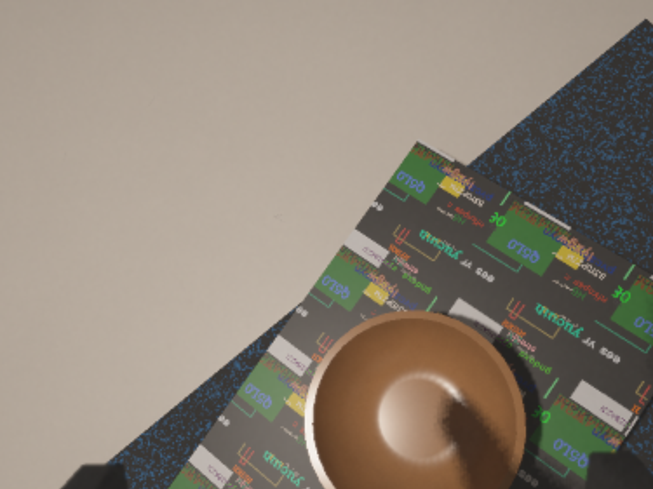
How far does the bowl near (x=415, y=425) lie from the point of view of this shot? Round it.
The bowl near (x=415, y=425) is at a depth of 0.24m.
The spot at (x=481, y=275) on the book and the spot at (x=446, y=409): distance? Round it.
A string stretched from the spot at (x=481, y=275) on the book to the spot at (x=446, y=409) would measure 0.06m.
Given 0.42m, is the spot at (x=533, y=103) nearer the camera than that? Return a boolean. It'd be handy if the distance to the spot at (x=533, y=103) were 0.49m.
True
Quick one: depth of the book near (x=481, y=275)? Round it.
The book near (x=481, y=275) sits 0.25m from the camera.
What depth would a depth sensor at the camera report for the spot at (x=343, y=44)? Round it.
The range from the camera to the spot at (x=343, y=44) is 0.32m.
